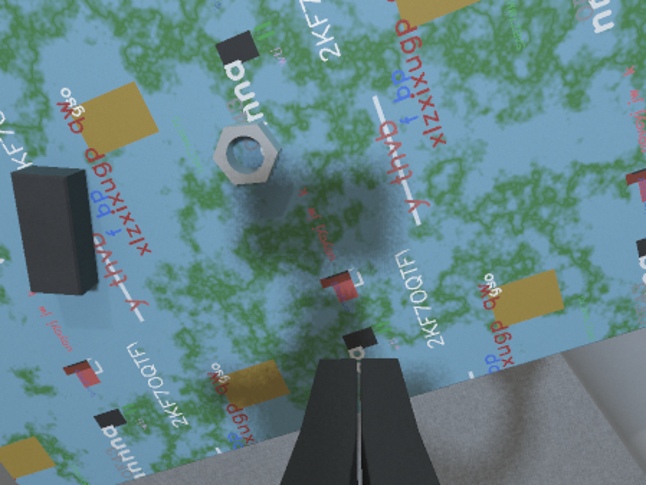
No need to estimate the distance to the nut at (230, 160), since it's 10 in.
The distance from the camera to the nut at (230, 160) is 10 in.
